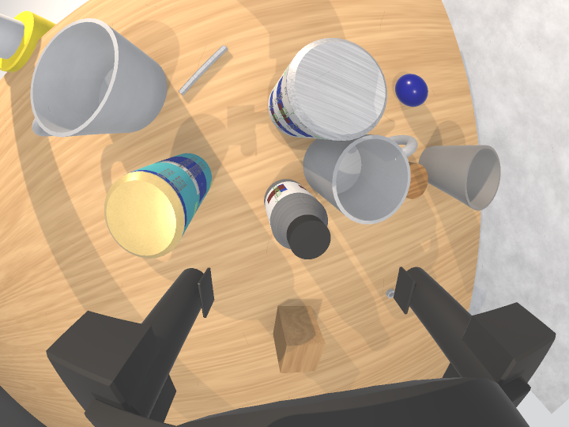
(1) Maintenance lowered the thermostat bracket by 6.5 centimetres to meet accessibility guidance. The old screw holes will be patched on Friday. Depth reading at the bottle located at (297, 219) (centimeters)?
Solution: Approx. 17.5 cm
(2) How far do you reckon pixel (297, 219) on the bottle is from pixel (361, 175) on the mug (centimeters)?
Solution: Approx. 13 cm
